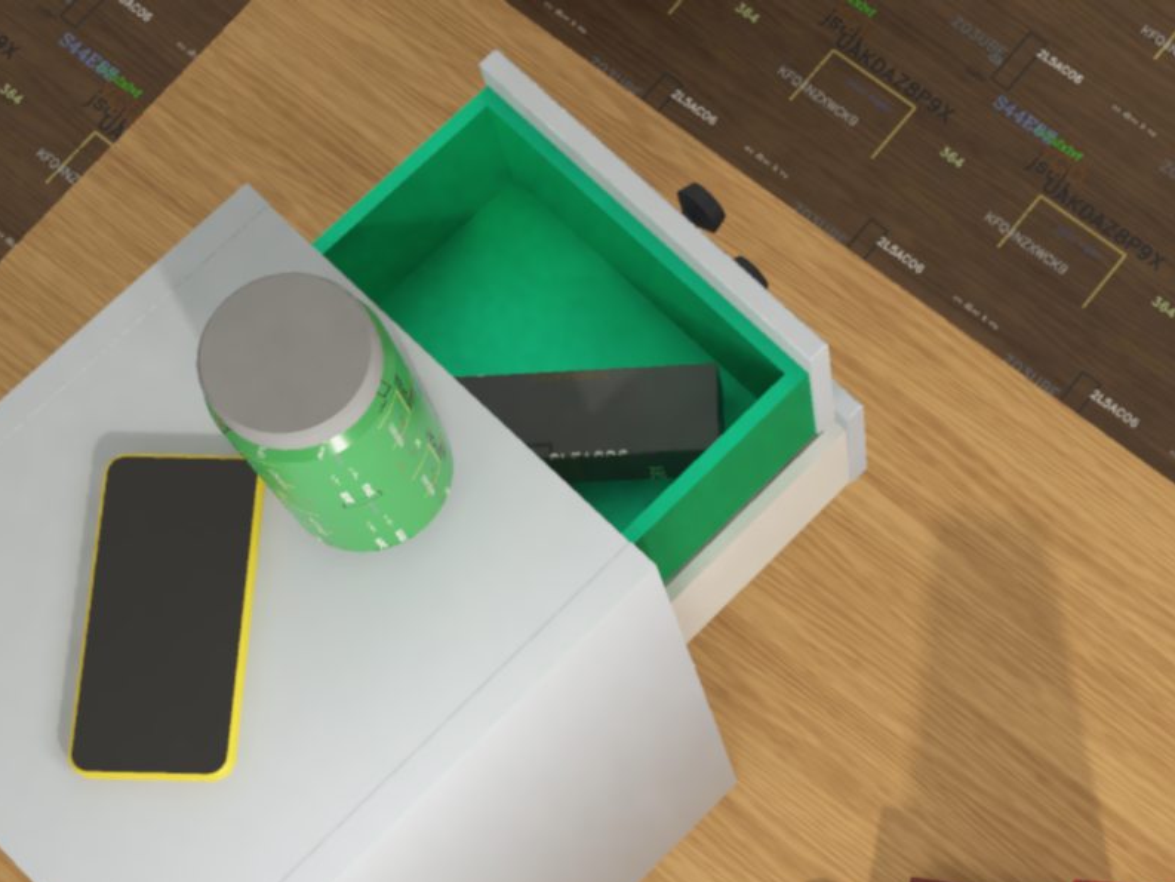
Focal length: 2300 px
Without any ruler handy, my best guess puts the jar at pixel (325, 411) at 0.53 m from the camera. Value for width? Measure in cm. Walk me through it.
Depth ≈ 92.0 cm
Edges: (256, 471), (398, 351)
Size in the image = √((398 − 256)² + (471 − 351)²) = 186 px
Actual size = depth × size in the image / focal length = 92.0 × 186 / 2300 = 7.4 cm
